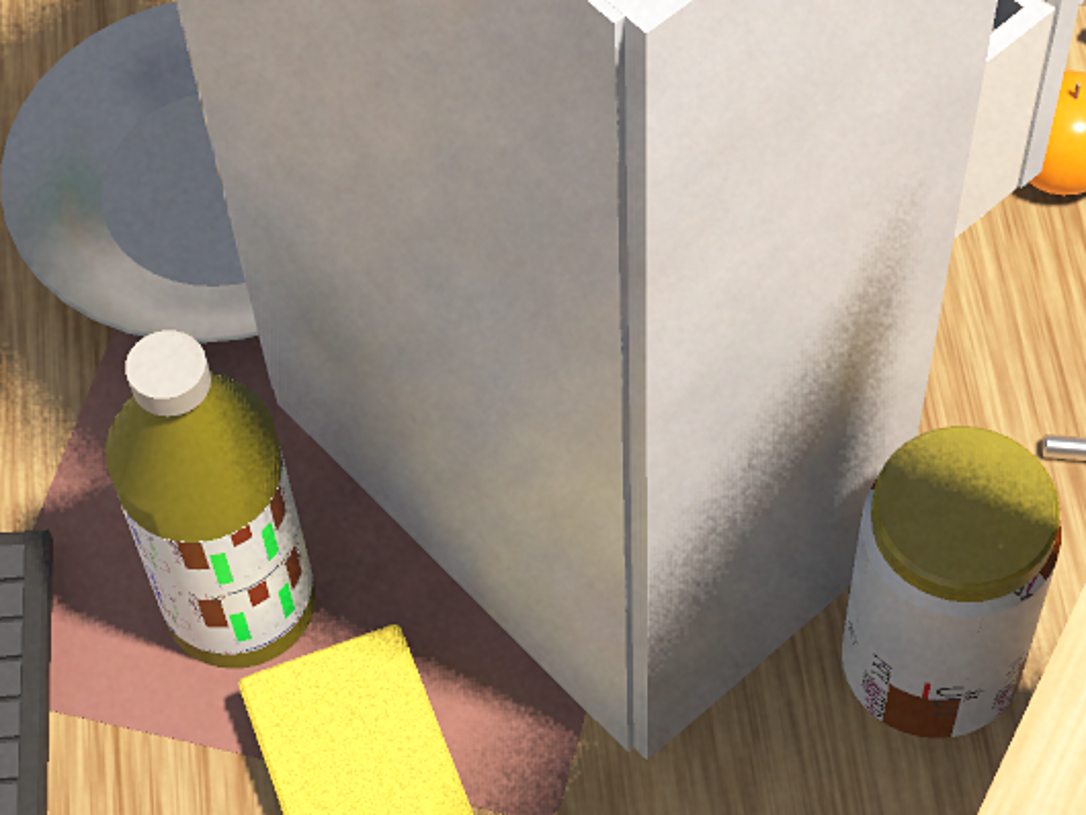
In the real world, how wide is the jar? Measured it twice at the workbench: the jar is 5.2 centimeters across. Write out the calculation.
Physical size ≈ 5.2 cm, as given
No estimate is needed, so the answer is 5.2 cm.
